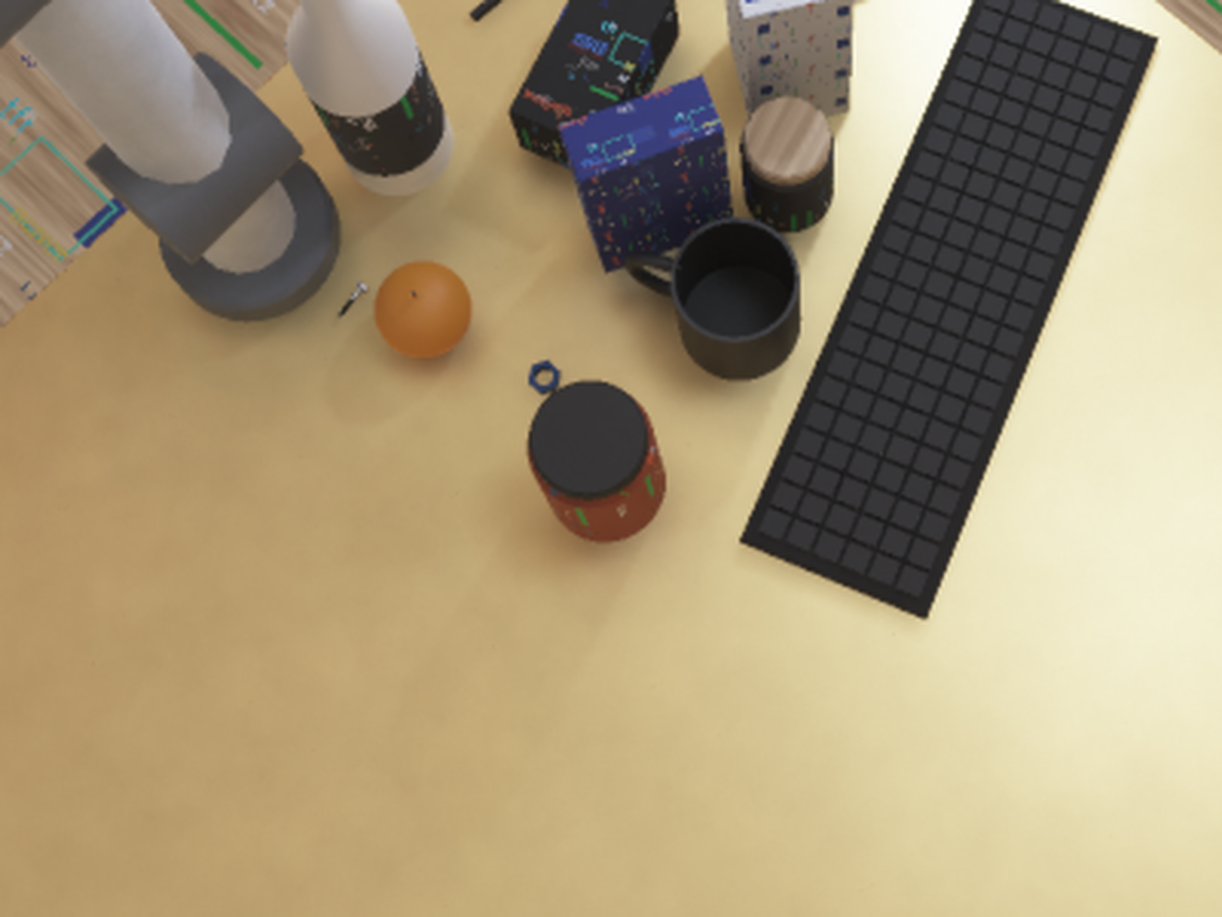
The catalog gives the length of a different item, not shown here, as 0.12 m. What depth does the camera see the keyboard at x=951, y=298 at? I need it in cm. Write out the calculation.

True span ≈ 43.0 cm
Edge pixels: (833, 579), (1063, 3)
Apparent span = √((1063 - 833)² + (579 - 3)²) = 620 px
Focal length ≈ 2330 px
Distance = focal length × true span / apparent span = 2330 × 43.0 / 620 = 161.6 cm
